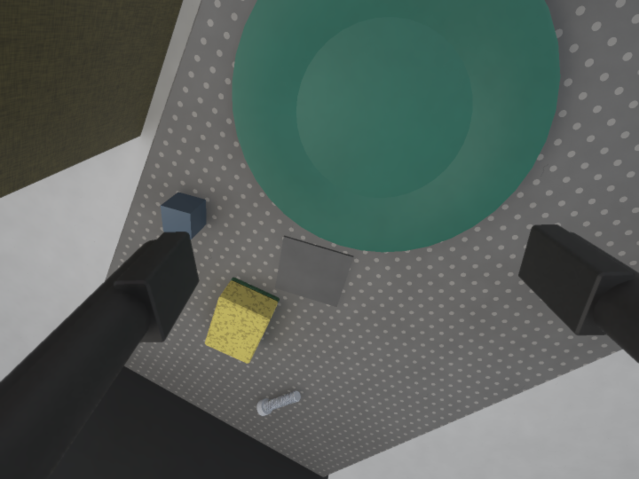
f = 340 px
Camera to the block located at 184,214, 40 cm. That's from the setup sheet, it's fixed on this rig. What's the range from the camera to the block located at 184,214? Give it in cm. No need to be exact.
40
